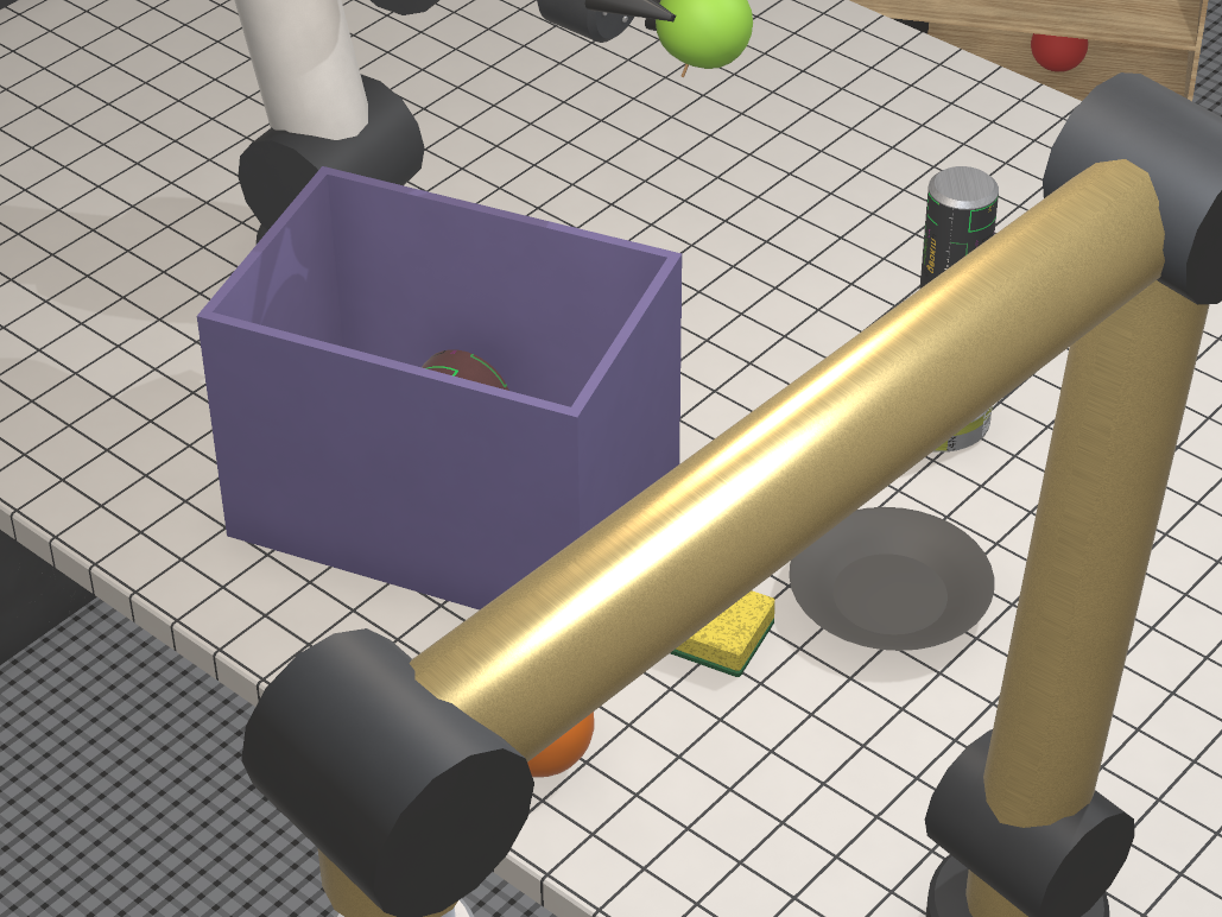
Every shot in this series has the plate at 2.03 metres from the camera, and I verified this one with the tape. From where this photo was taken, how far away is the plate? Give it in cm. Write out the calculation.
Distance from the camera ≈ 203.0 cm (as stated)
So the depth is 203.0 cm.
